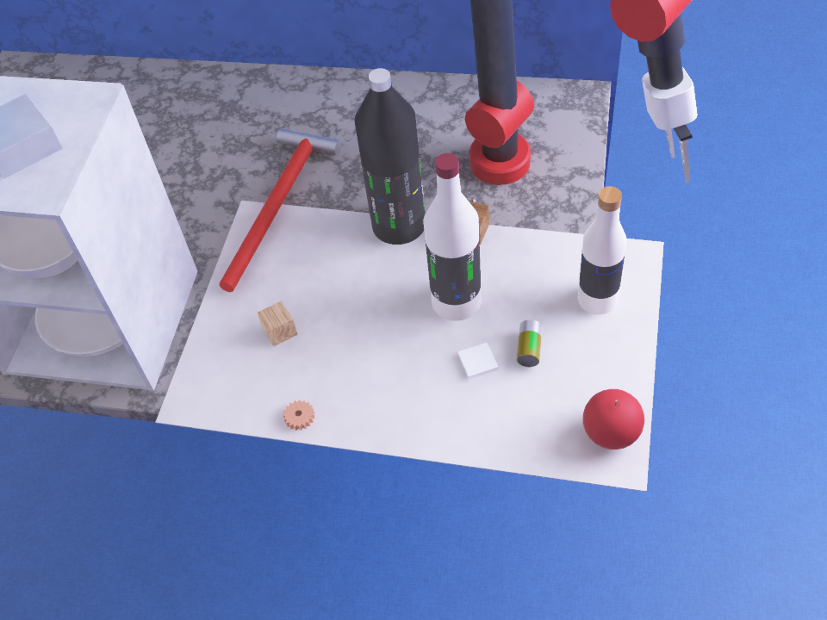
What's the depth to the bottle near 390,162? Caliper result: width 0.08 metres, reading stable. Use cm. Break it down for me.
Physical size ≈ 8.0 cm (given)
Endpoints: (361, 159), (418, 153)
Size in the image = √((418 - 361)² + (159 - 153)²) = 57 px
Focal length ≈ 1020 px
Distance = focal length · physical size / size in the image = 1020 · 8.0 / 57 = 143.2 cm
